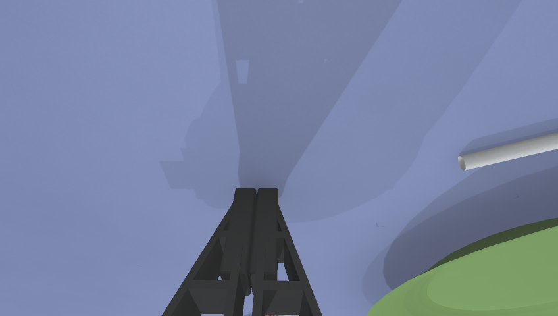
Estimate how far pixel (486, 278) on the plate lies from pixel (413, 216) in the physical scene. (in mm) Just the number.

96

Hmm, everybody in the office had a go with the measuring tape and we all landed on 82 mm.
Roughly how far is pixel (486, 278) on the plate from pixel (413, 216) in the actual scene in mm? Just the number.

82

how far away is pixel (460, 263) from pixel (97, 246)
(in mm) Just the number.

187

